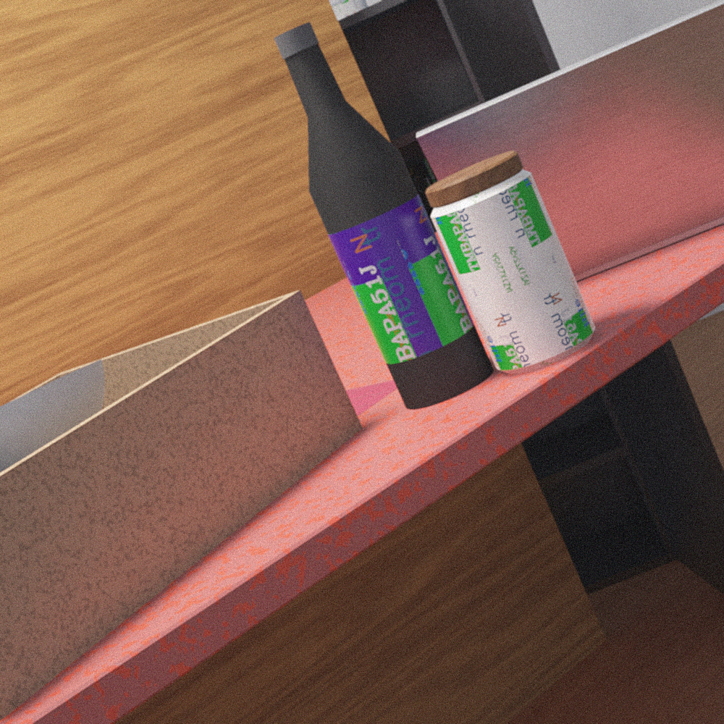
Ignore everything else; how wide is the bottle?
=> 3 inches.
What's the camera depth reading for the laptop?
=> 47 inches.
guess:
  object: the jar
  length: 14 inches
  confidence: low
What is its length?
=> 6 inches.
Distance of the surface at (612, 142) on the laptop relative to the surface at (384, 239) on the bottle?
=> 11 inches.
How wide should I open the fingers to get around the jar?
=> 3 inches.
